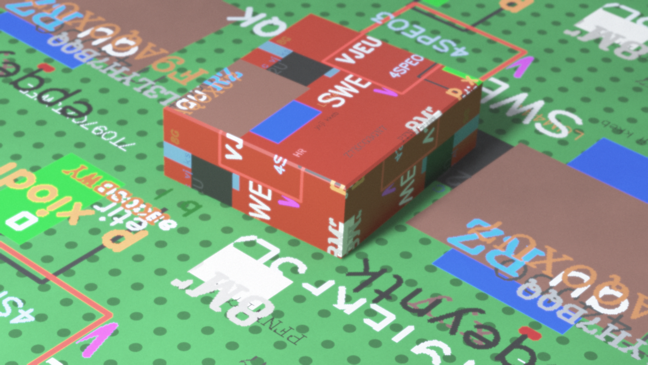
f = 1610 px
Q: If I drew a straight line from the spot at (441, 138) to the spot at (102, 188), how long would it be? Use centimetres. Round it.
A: About 11 centimeters apart.
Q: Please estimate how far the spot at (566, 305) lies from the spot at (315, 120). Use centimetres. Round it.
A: approx 10 centimeters
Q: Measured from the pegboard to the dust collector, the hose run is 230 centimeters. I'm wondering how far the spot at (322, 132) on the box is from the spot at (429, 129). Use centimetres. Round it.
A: I'd say 4 centimeters.
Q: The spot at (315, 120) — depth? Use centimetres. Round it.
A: Roughly 52 centimeters.
